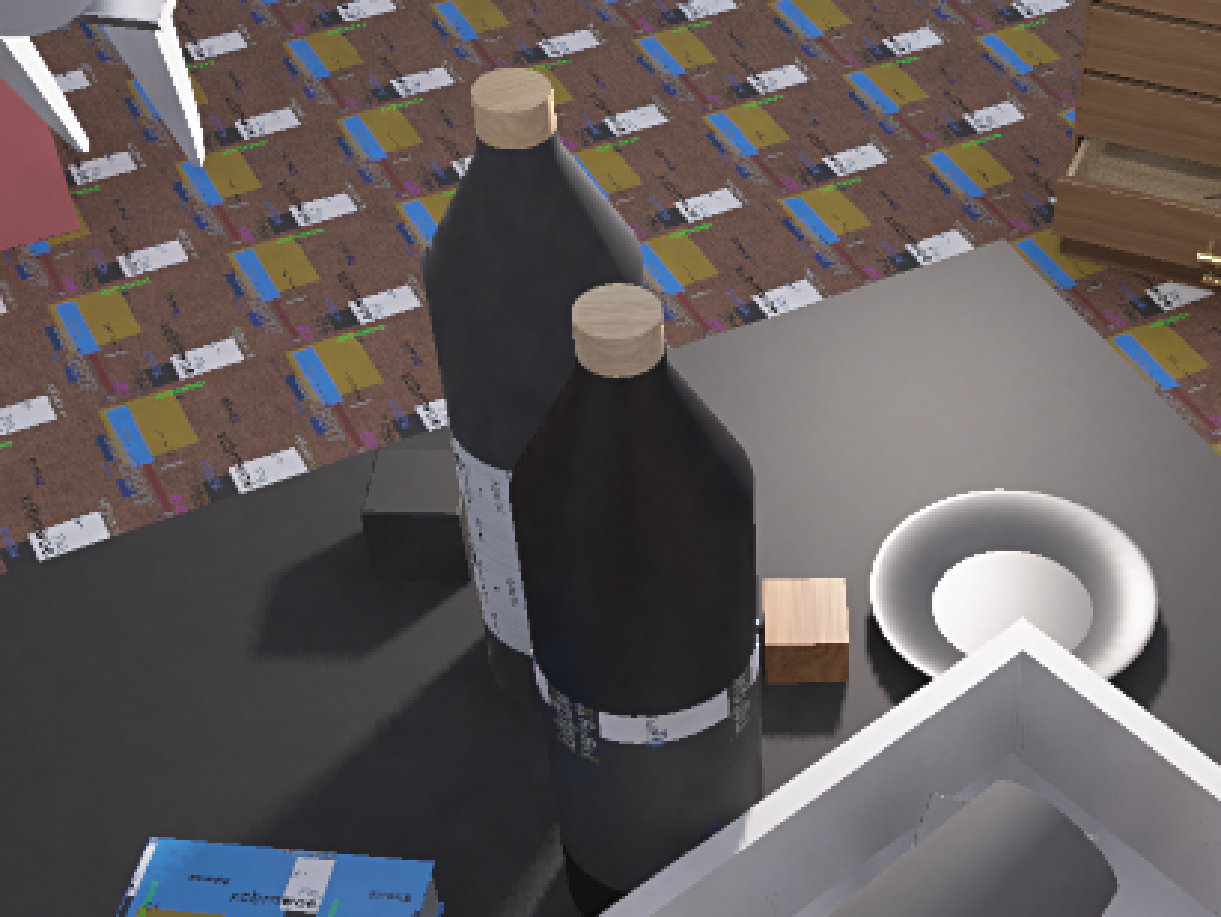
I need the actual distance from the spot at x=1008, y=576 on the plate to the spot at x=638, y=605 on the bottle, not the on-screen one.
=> 34.5 centimetres
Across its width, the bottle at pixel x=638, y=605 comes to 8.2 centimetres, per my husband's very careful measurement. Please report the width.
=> 8.2 centimetres
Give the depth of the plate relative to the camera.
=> 102.6 centimetres
